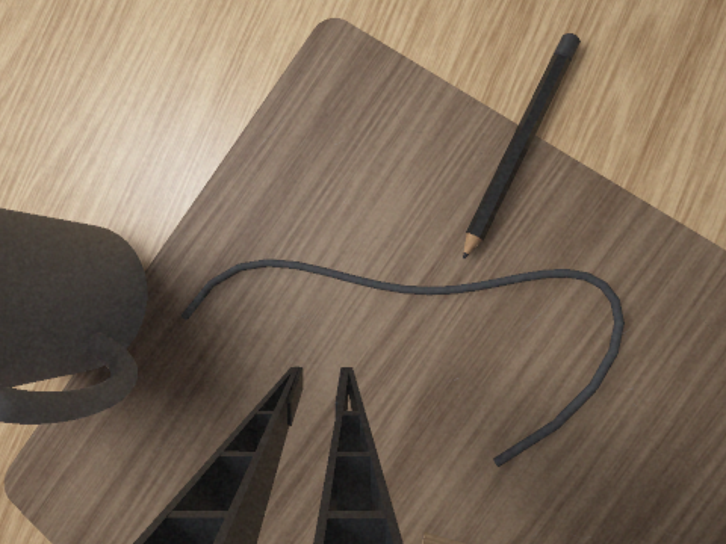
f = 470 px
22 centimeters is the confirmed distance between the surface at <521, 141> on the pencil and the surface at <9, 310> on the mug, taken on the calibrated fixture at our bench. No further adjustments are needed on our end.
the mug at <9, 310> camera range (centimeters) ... 17.9
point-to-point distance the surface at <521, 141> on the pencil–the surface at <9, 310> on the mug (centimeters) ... 22
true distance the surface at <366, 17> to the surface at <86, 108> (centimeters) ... 16.7
